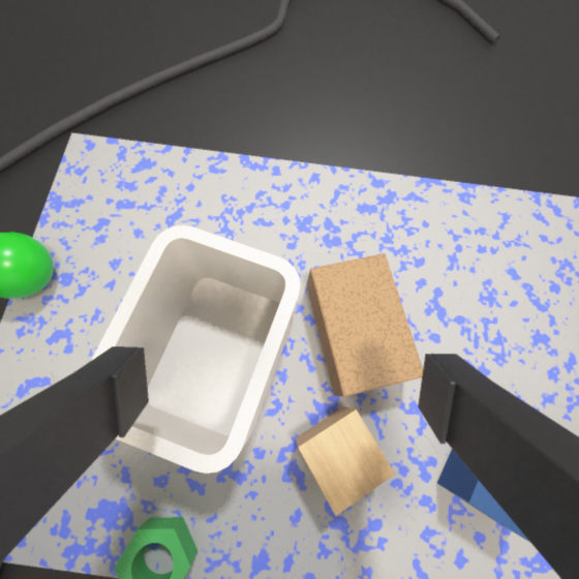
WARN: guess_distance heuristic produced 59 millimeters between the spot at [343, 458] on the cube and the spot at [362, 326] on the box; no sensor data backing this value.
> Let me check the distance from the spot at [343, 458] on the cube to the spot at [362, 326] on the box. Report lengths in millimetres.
67
